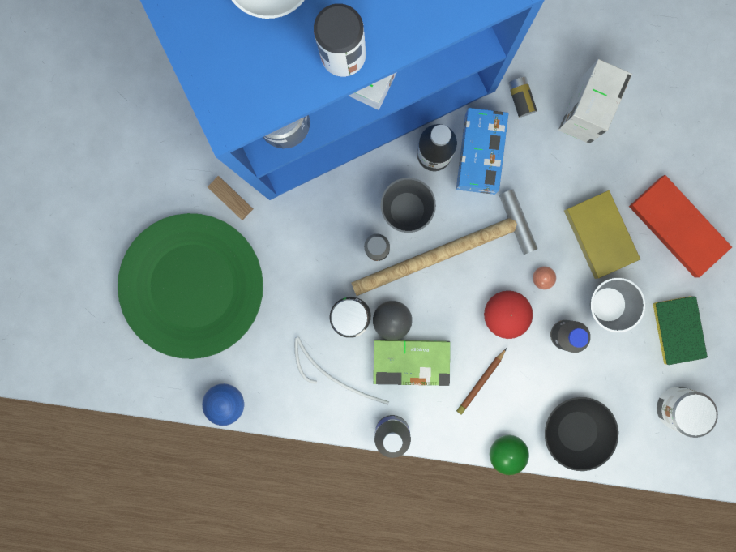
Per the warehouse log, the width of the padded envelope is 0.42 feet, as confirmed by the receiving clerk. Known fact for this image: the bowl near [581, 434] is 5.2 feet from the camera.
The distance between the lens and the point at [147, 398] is 5.2 feet.
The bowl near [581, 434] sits 5.2 feet from the camera.
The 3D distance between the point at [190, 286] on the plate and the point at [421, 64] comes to 1.6 feet.
